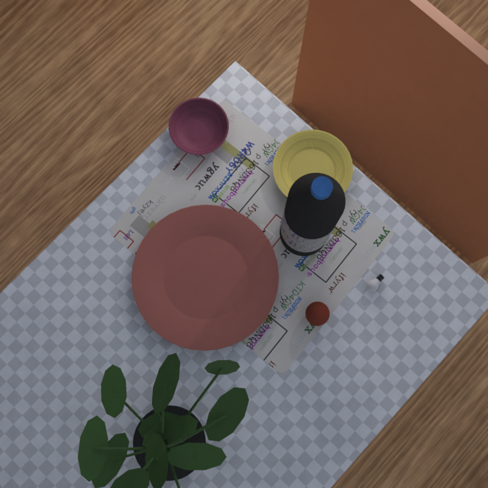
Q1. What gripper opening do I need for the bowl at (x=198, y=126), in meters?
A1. 0.111

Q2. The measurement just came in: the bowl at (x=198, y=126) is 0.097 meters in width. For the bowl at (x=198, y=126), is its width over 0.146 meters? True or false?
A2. False.

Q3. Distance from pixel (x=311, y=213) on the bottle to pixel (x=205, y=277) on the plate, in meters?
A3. 0.273

